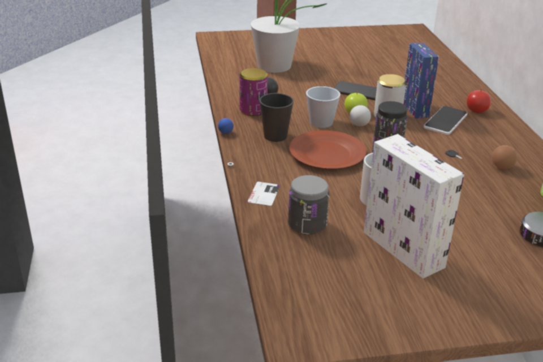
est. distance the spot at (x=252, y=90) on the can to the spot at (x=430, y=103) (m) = 0.48
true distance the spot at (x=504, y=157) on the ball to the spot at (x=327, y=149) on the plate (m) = 0.41
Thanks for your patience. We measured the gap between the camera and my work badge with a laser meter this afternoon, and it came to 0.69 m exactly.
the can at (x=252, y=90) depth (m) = 1.81
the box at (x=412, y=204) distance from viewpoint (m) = 1.27
